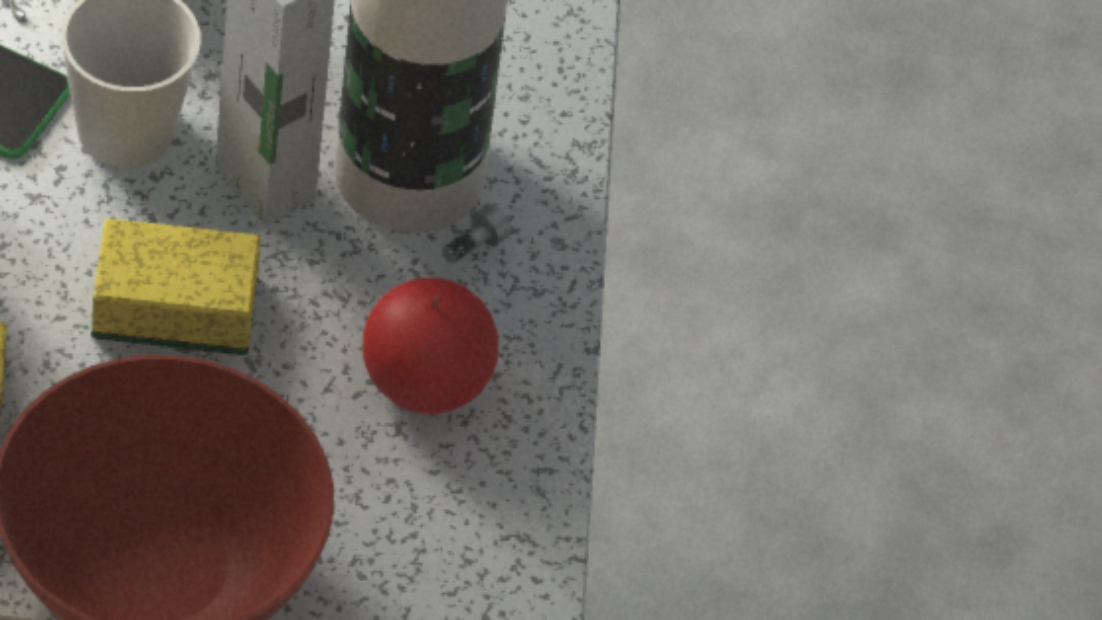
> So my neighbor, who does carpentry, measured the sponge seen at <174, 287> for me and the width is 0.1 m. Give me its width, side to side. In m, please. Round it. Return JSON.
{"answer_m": 0.1}
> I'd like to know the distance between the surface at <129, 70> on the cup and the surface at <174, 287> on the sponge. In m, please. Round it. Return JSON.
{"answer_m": 0.2}
